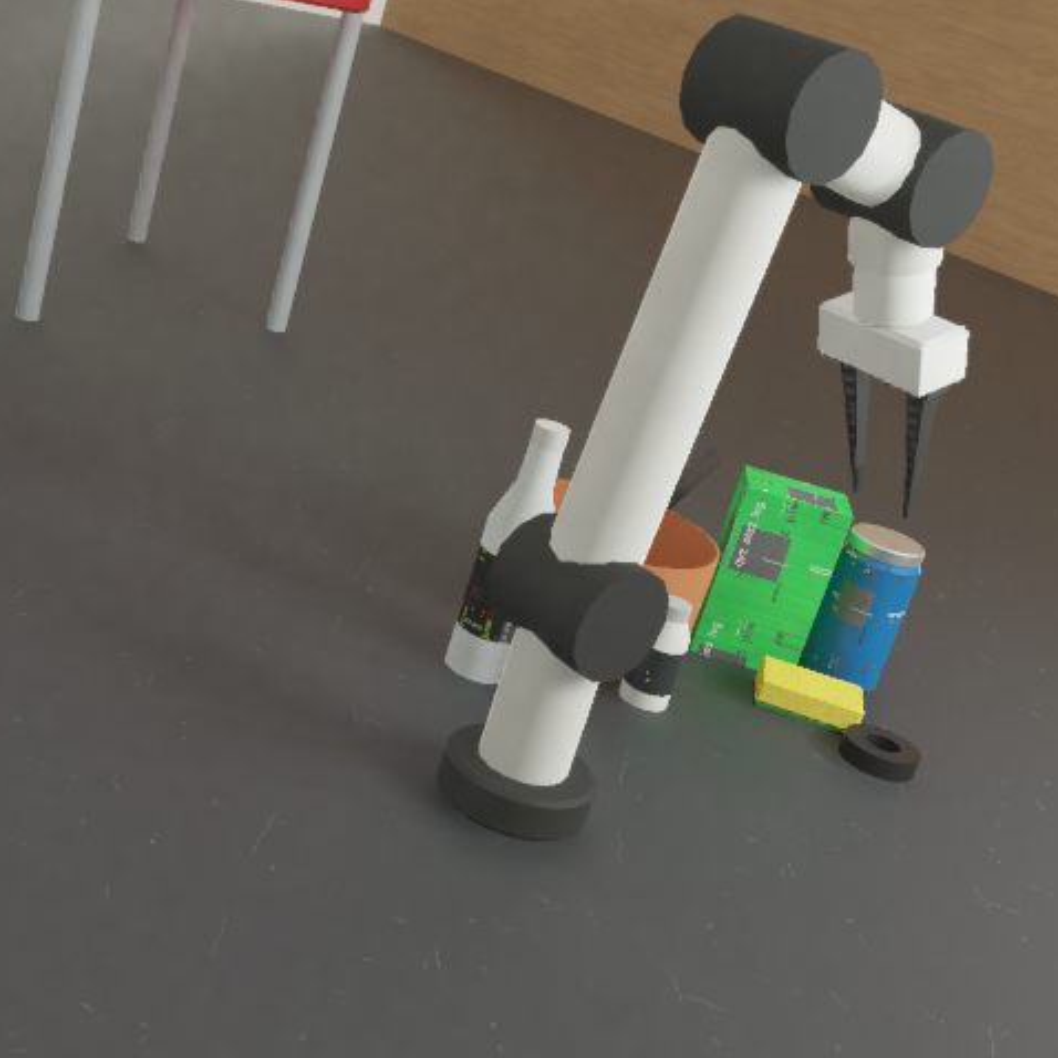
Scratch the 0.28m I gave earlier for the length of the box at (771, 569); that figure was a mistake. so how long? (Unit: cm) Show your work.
Distance from the camera ≈ 171.9 cm
Opposite edges: (740, 664), (800, 482)
Apparent size = √((800 - 740)² + (664 - 482)²) = 192 px
Focal length ≈ 1790 px
Actual size = distance from the camera · apparent size / focal length = 171.9 · 192 / 1790 = 18.4 cm
